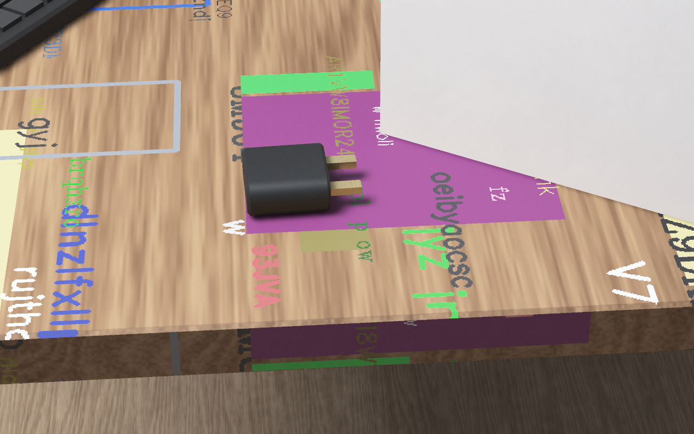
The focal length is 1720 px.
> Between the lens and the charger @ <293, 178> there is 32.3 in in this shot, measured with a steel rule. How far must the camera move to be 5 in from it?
27.3 in
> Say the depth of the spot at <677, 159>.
31.7 in
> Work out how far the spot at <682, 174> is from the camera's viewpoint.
31.8 in
